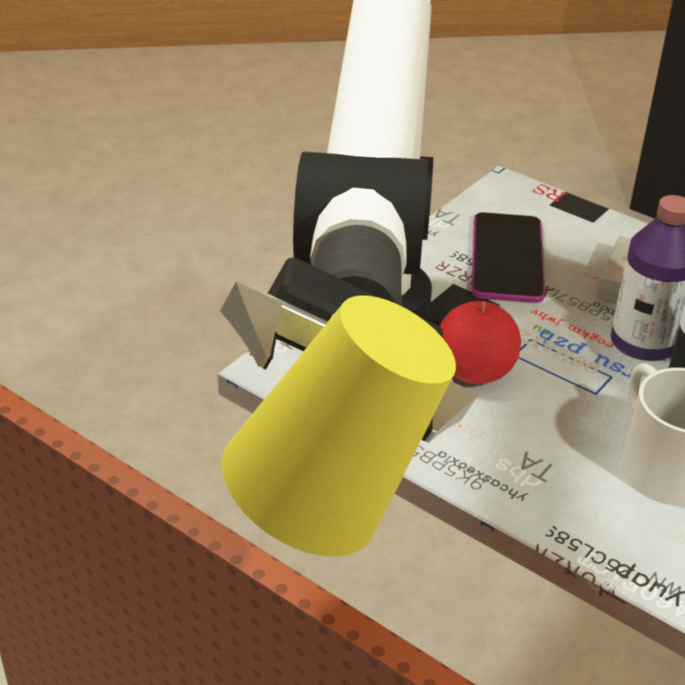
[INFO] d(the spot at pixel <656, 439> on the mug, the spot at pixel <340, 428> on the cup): 483 mm
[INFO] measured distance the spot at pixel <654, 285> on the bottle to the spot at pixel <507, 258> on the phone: 207 mm
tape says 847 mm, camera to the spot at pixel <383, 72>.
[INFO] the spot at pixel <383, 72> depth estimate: 847 mm
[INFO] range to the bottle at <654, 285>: 1097 mm
